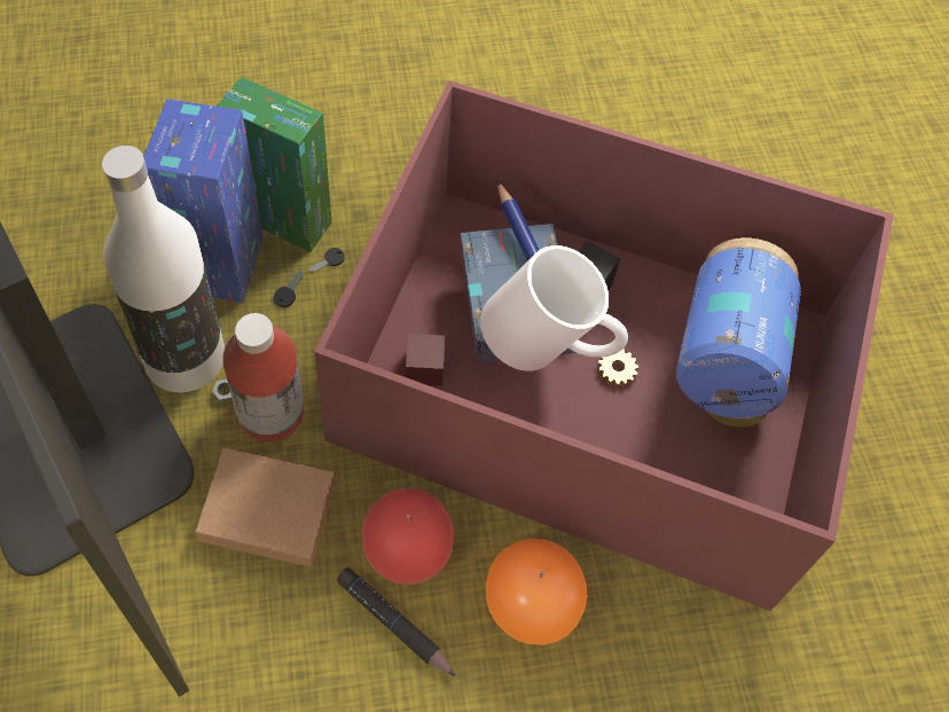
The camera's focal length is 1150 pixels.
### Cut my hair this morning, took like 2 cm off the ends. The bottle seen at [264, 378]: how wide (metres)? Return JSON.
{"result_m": 0.058}

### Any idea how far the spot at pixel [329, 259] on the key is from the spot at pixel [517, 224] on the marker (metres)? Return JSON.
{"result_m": 0.204}

